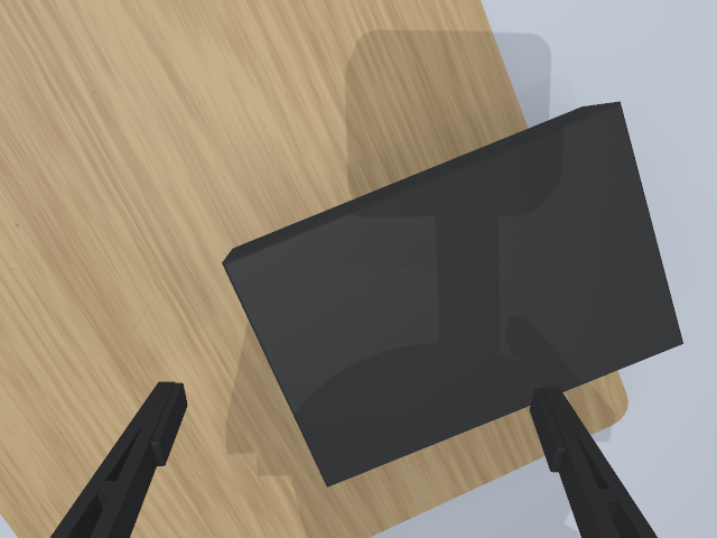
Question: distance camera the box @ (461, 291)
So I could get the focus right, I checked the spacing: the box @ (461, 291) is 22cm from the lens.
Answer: 22cm.

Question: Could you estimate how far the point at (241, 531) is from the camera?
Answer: About 27.2cm.

